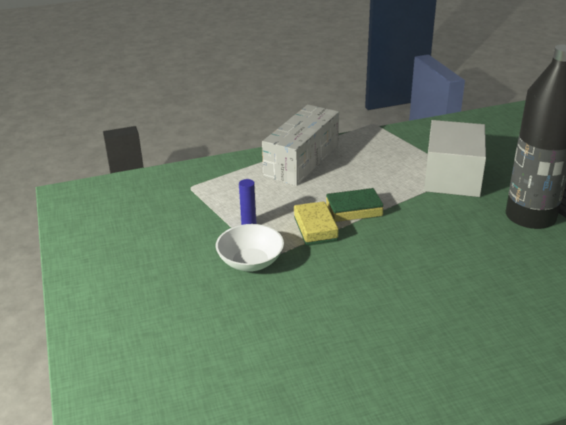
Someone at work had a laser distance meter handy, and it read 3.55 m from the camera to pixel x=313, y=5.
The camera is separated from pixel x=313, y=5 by 3.55 m.
